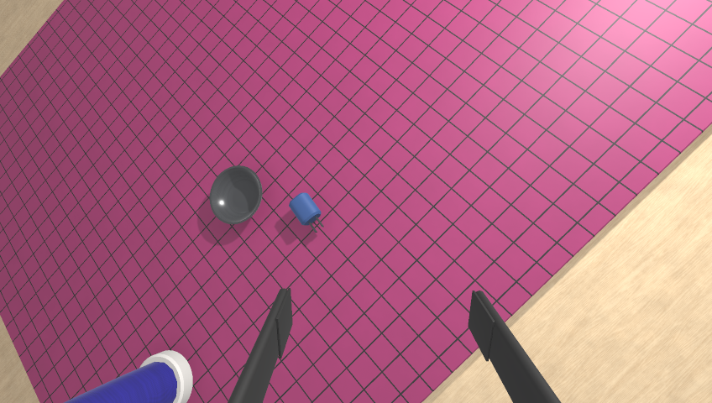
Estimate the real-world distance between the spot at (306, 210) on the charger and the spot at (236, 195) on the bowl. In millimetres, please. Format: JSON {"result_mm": 136}
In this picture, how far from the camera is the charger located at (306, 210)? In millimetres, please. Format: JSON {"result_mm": 423}
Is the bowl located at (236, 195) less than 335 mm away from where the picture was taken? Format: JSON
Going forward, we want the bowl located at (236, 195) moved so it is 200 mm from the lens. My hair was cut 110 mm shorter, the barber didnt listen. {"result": false}
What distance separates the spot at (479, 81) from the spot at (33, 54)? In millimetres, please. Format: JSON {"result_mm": 932}
